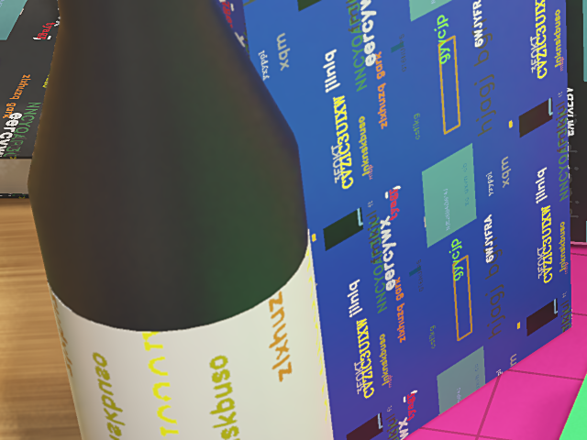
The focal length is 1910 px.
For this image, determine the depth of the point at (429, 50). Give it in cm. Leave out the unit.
48.3
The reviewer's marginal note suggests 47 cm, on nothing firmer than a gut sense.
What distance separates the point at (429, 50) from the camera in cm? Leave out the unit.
48.3
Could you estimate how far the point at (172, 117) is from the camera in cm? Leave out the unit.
38.9
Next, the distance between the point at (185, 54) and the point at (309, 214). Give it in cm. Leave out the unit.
10
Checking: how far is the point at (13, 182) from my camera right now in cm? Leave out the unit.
66.2
